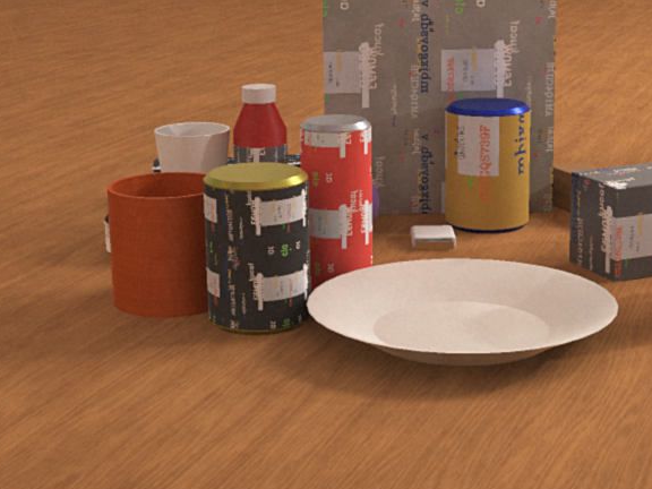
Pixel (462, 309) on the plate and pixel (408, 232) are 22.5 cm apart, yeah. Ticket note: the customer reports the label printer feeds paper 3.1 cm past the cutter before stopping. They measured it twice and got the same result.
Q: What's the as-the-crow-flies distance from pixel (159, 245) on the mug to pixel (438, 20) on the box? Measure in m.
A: ~0.373 metres.
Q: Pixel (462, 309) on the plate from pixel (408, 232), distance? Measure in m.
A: 0.225 metres.
